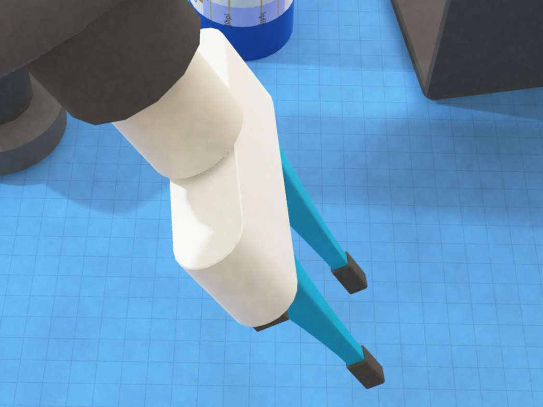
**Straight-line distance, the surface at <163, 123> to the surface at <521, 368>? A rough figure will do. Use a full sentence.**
The direct distance between the surface at <163, 123> and the surface at <521, 368> works out to 45 cm.

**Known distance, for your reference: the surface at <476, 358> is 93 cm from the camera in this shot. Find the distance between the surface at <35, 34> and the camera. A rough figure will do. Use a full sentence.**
The camera is separated from the surface at <35, 34> by 44 cm.

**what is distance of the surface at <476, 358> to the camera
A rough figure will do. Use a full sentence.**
The z-distance from the camera to the surface at <476, 358> is 93 cm.

